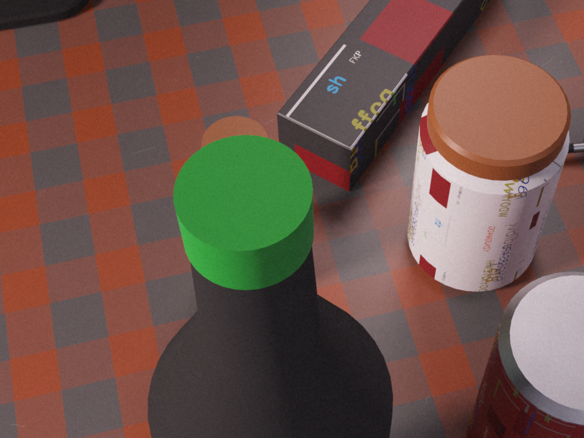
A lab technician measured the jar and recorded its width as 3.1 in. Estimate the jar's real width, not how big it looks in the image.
3.1 in
